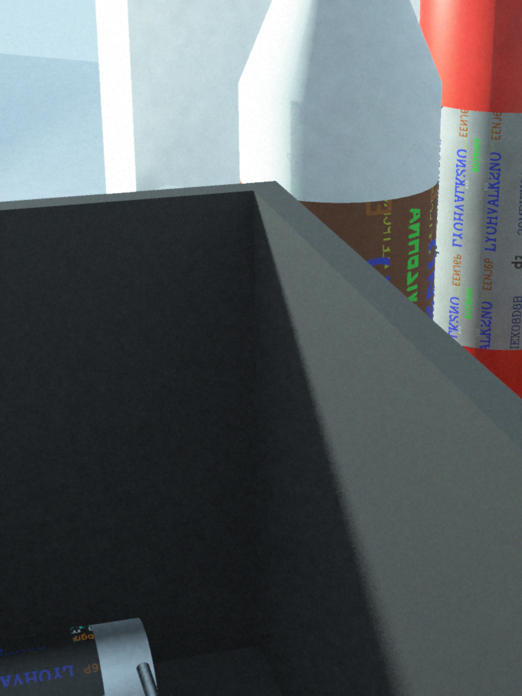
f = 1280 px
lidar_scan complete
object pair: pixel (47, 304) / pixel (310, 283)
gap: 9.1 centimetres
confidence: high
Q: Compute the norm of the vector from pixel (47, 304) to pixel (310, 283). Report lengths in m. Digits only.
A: 0.091
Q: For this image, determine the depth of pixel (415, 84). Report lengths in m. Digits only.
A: 0.453
